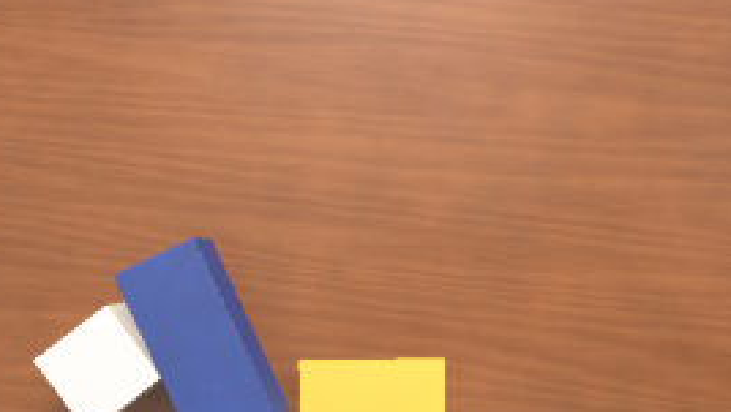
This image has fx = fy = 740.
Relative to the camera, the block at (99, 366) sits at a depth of 32.5cm.
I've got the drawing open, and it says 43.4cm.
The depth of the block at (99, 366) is 43.4cm.
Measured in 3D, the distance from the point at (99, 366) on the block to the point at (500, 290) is 25.9cm.
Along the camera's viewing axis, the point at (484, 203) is 49.6cm out.
